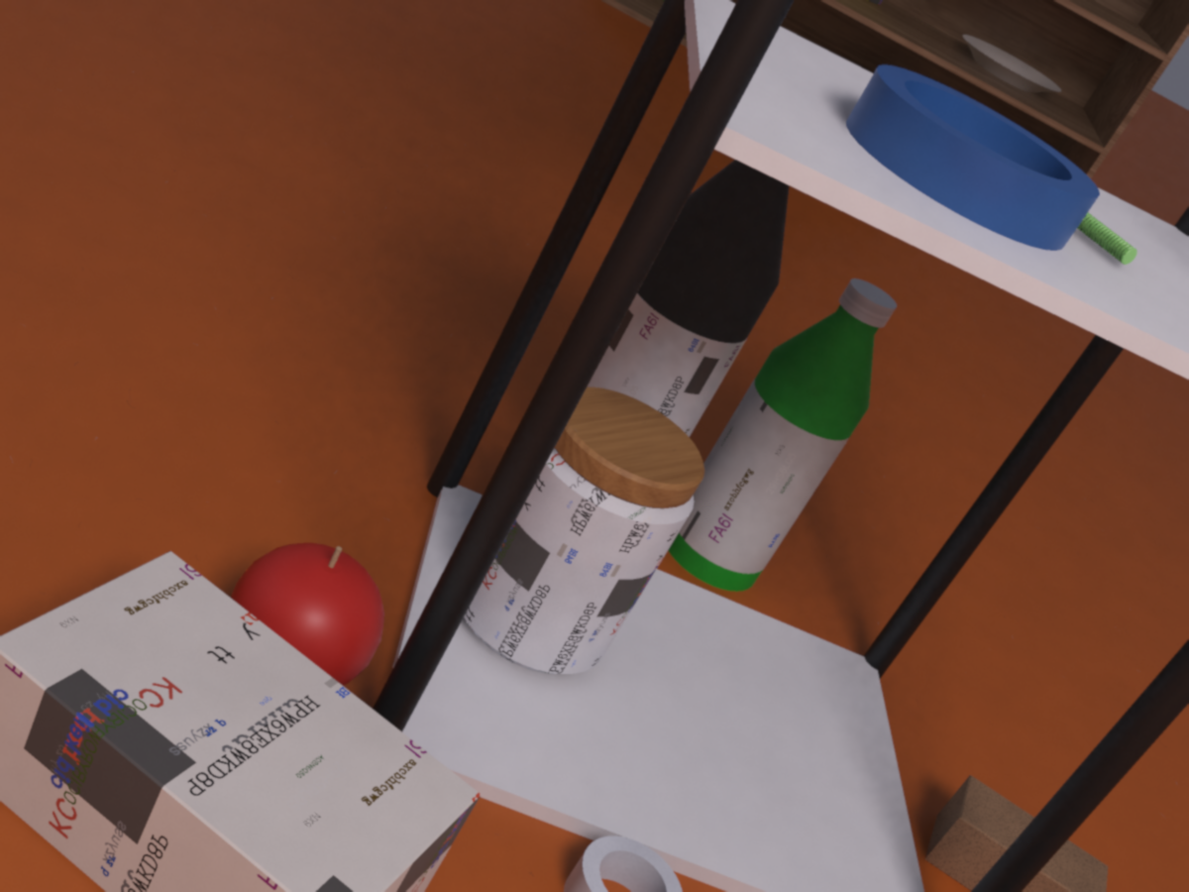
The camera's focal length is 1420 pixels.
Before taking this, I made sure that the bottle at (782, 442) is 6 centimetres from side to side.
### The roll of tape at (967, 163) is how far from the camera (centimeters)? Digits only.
49

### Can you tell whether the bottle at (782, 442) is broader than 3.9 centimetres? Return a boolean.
true

